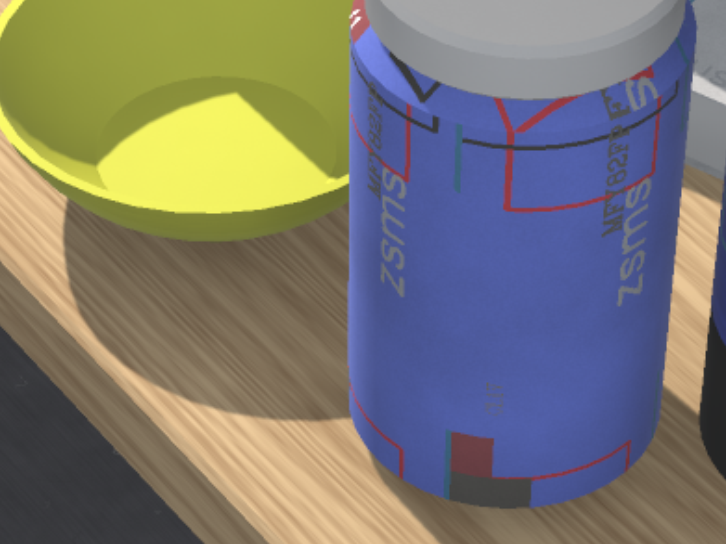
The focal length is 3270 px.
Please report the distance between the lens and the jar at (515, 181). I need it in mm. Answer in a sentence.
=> The jar at (515, 181) sits 721 millimetres from the camera.
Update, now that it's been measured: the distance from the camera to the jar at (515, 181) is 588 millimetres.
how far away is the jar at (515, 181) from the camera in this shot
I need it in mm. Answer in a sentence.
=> The depth of the jar at (515, 181) is 588 millimetres.
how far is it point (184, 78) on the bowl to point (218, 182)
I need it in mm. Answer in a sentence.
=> Point (184, 78) on the bowl and point (218, 182) are 37 millimetres apart.
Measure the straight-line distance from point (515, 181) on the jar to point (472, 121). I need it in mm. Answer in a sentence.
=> Taking depth into account, point (515, 181) on the jar and point (472, 121) are 14 millimetres apart.
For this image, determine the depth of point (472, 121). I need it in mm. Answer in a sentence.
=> In camera coordinates, point (472, 121) has a depth of 582 millimetres.
